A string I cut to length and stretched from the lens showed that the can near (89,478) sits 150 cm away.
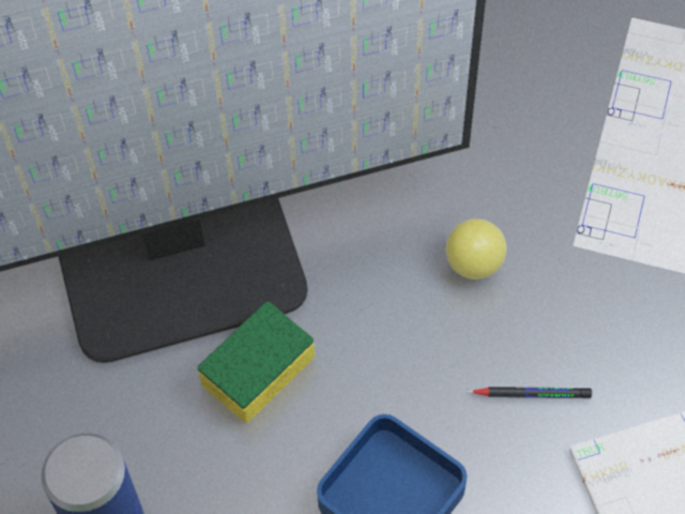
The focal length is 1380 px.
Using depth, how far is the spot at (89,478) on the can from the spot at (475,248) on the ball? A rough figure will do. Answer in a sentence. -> The spot at (89,478) on the can and the spot at (475,248) on the ball are 57 cm apart.
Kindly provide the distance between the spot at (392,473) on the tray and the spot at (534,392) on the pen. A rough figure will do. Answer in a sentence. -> From the spot at (392,473) on the tray to the spot at (534,392) on the pen it is 21 cm.
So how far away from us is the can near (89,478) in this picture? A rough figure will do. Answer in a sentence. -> In camera coordinates, the can near (89,478) has a depth of 150 cm.
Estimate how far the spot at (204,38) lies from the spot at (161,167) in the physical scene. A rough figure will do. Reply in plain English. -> Straight-line distance, the spot at (161,167) to the spot at (204,38): 22 cm.
